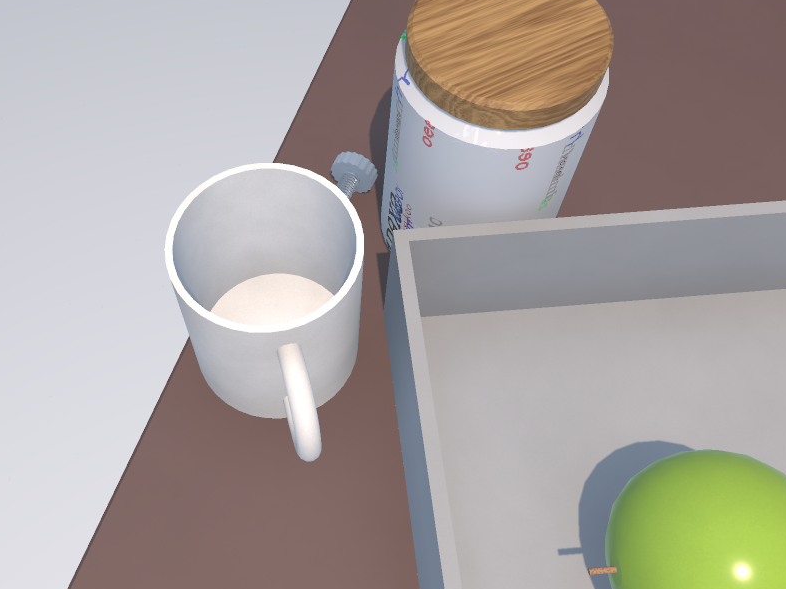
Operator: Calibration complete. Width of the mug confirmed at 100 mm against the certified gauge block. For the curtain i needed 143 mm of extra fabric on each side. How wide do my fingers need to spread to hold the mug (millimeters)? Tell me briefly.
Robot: The physical width of the mug comes out to 100 mm.
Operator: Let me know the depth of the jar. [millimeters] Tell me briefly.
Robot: The distance from the camera to the jar is 412 mm.
